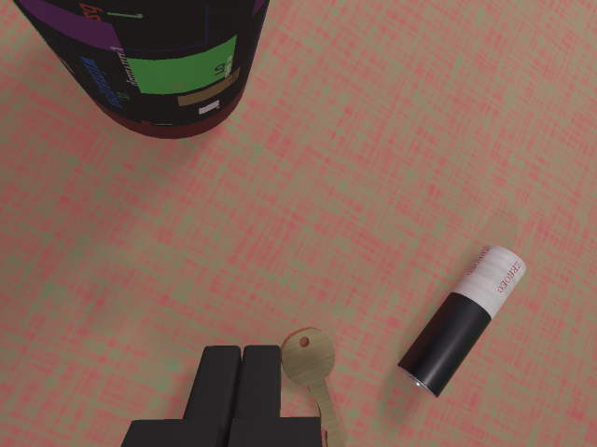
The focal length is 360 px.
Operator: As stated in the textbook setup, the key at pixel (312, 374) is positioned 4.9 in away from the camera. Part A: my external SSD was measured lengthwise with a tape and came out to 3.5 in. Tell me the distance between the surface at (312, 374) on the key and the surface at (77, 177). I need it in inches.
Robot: 4
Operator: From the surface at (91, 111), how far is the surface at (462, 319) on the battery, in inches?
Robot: 5.6
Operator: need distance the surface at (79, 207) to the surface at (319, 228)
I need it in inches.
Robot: 3.1
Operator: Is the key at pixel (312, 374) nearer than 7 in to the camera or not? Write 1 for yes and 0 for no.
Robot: 1
